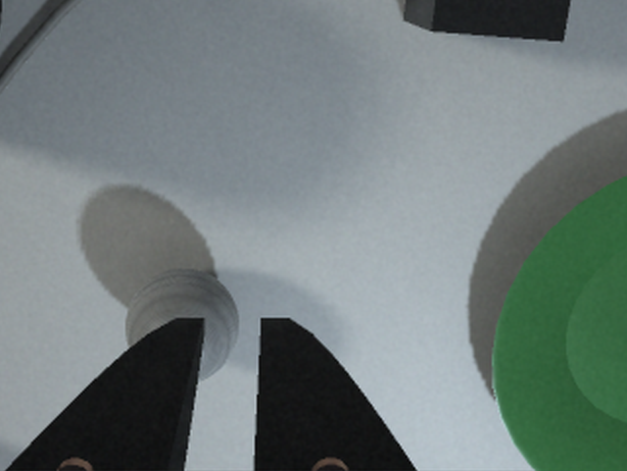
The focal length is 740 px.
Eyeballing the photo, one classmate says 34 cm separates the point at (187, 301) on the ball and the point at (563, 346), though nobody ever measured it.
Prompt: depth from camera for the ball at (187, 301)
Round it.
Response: About 25 cm

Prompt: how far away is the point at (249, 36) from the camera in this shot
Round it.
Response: About 25 cm

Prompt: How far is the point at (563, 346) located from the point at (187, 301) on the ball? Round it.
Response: About 15 cm

